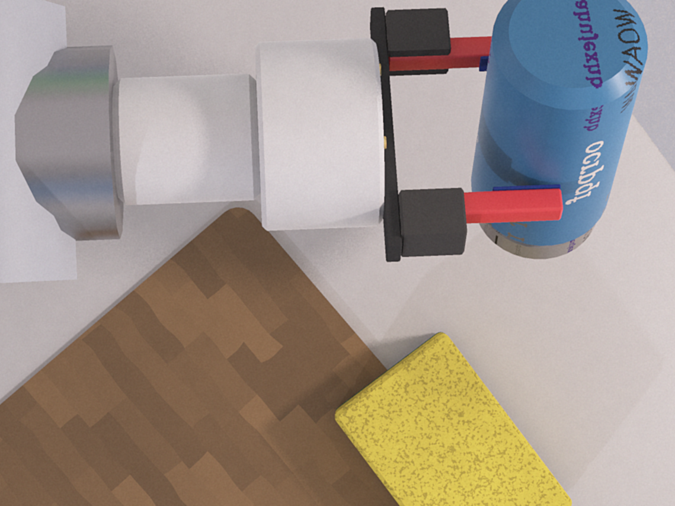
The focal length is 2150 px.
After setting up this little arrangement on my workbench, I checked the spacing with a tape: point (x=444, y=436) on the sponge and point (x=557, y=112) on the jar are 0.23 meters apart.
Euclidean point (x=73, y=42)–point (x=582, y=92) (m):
0.312
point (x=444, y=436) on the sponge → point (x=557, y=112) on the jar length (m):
0.23
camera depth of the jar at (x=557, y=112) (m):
0.789
